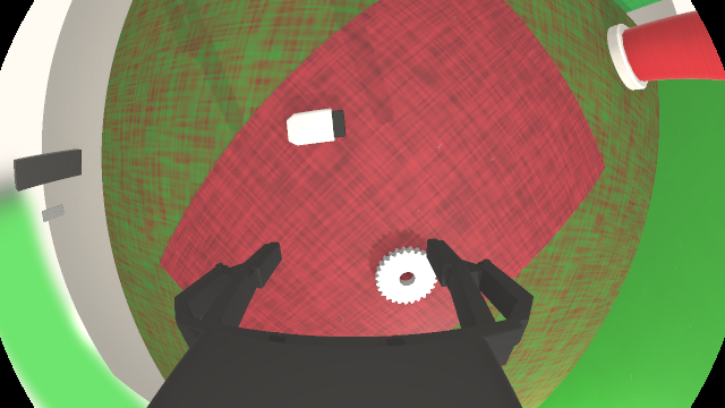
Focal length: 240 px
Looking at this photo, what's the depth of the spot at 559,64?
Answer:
approx. 5.9 inches
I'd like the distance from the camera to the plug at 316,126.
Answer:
approx. 6.5 inches
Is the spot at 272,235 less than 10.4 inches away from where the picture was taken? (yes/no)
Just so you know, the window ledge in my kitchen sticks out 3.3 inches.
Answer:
yes
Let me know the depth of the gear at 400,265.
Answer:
approx. 7.4 inches
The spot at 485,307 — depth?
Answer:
approx. 2.9 inches
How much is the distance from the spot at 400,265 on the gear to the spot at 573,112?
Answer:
approx. 9 inches
